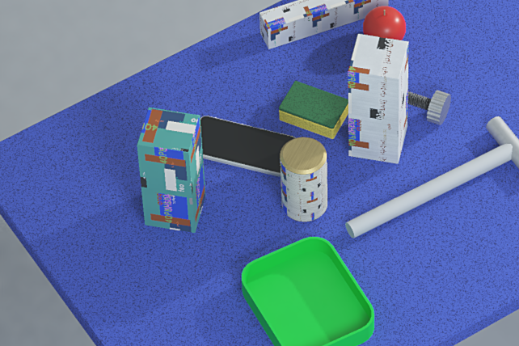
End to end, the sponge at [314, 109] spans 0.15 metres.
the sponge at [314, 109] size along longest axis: 0.15 metres
